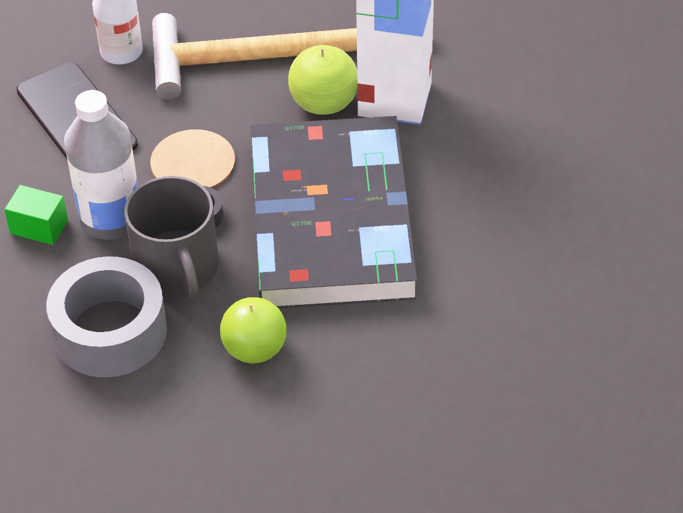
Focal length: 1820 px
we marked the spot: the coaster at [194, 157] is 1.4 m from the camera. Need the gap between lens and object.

1.4 m

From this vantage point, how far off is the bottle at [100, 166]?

approx. 1.3 m

